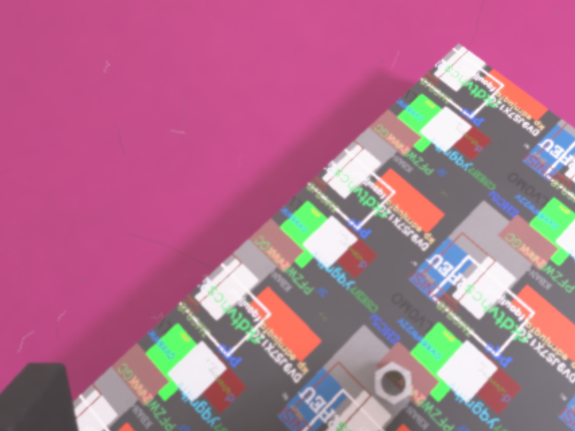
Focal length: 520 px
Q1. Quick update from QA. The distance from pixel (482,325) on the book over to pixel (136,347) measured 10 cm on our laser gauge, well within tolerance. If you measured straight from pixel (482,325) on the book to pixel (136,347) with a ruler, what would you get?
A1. 10 cm

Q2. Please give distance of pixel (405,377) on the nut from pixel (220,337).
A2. 5 cm

